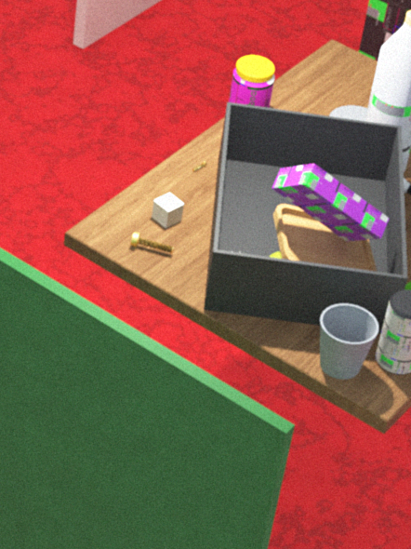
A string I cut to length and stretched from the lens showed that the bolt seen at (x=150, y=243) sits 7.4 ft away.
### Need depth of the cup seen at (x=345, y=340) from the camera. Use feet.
That's 7.1 ft.

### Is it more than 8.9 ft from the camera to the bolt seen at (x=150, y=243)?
No

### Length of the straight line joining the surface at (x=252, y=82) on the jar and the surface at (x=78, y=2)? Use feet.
Straight line: 4.8 ft.

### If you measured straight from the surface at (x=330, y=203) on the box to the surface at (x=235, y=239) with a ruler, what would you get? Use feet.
It comes to 0.6 ft.

